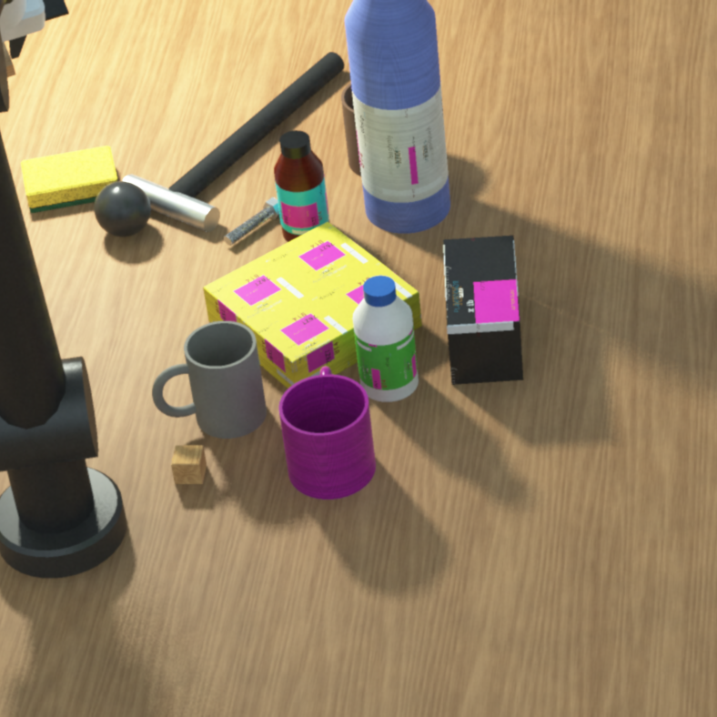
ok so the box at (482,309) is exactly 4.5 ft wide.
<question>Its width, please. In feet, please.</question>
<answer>About 0.2 ft, going by the photo. Is 4.5 ft a typo?</answer>
